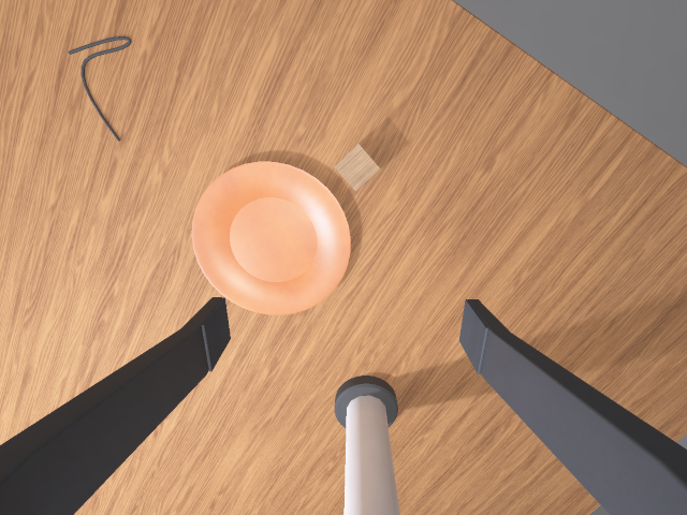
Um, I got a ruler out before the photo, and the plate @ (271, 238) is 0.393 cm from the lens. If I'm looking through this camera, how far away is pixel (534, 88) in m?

0.338 m

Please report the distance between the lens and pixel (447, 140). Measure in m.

0.356 m

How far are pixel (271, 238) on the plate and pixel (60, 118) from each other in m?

0.264 m

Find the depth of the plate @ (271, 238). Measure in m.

That 0.393 cm doesn't fit this picture. I'd estimate 0.393 m.

